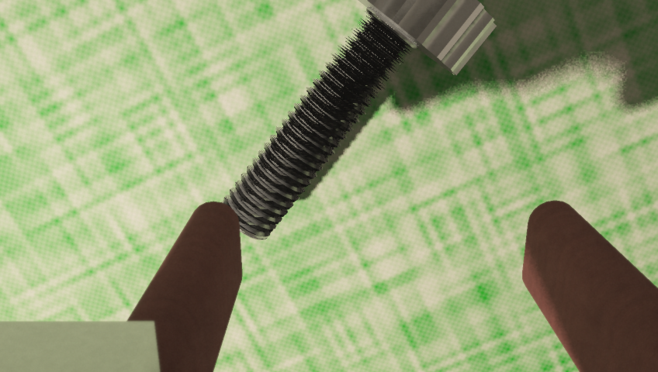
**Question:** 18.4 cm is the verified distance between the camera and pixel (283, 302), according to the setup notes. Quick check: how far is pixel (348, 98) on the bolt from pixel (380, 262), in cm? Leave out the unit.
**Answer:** 6

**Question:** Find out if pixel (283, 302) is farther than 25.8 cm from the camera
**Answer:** no

